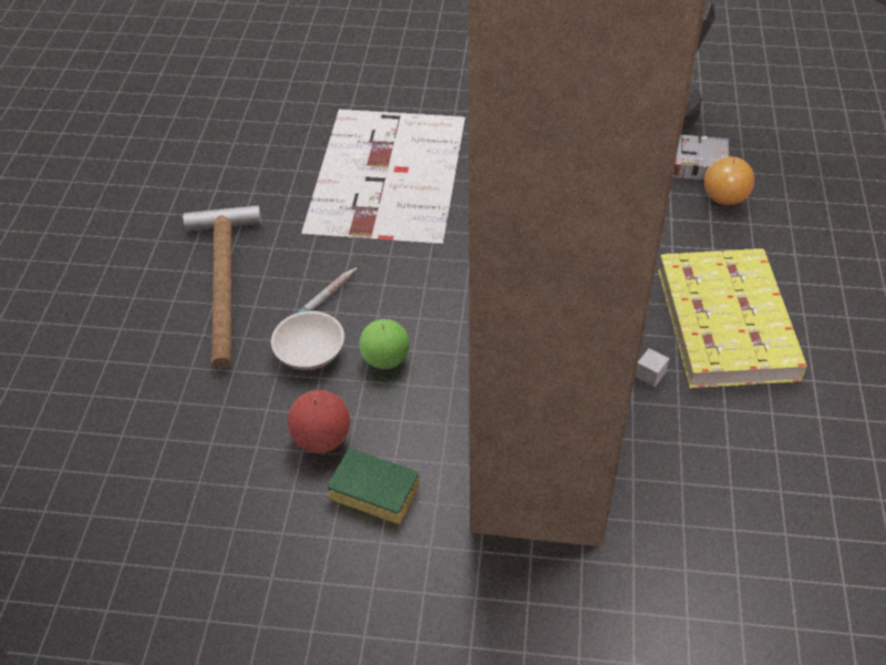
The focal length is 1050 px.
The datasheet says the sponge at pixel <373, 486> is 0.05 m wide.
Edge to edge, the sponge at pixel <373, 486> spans 0.05 m.
